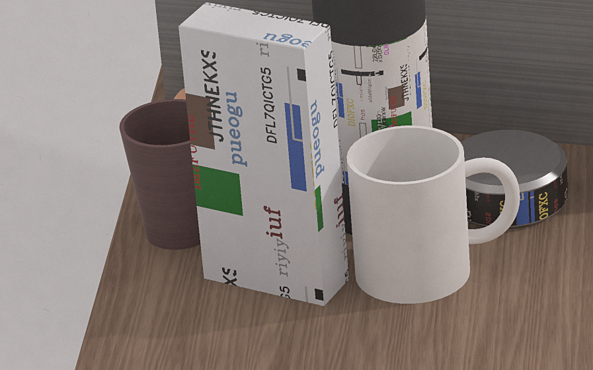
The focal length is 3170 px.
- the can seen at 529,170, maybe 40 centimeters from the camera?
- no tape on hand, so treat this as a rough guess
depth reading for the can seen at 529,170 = 217 centimeters
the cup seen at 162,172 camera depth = 214 centimeters
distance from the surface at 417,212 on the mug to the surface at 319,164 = 7 centimeters
